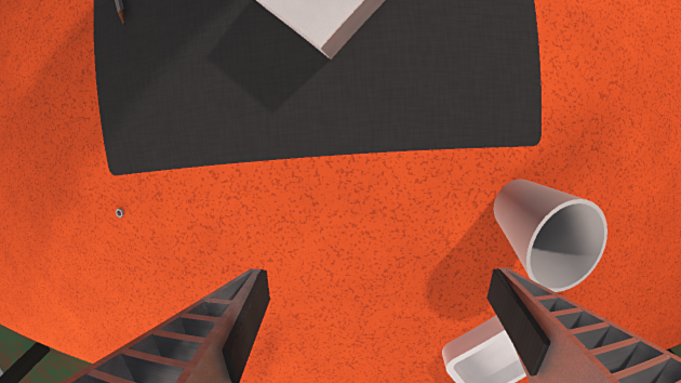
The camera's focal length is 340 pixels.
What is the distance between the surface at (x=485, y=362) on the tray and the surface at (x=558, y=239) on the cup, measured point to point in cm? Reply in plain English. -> Around 18.7 cm.
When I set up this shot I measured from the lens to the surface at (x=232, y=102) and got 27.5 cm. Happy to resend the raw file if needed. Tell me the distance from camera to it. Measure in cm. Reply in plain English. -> The camera is 27.5 cm from the surface at (x=232, y=102).
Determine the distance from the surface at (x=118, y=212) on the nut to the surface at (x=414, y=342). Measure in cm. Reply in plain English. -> It comes to 35.3 cm.
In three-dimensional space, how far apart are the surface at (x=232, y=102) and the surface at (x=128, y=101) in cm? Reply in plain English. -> 11.8 cm
